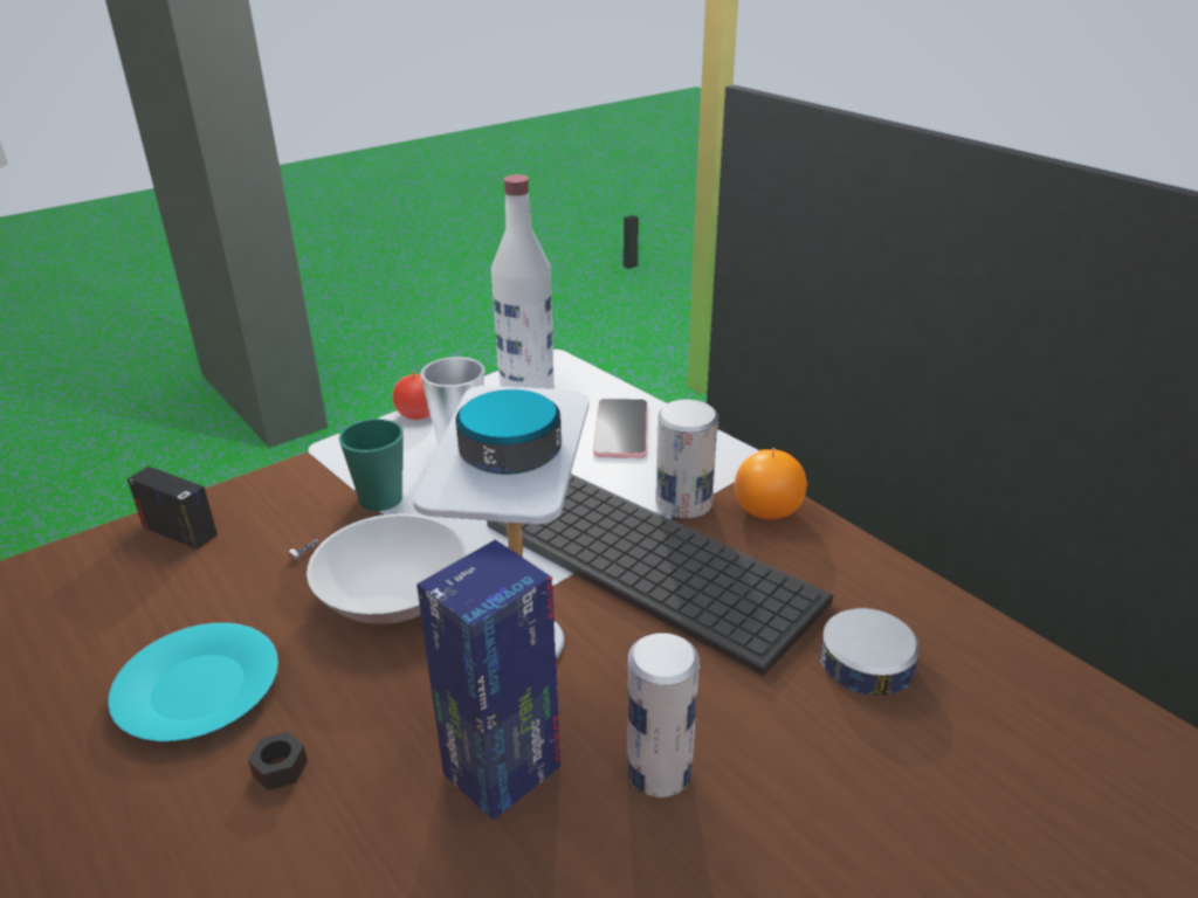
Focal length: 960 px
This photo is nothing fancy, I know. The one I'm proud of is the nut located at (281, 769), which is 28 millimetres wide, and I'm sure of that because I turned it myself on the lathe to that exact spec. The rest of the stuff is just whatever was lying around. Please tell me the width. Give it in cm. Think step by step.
Physical span = 2.8 cm (your figure)
No estimate is needed, so the answer is 2.8 cm.
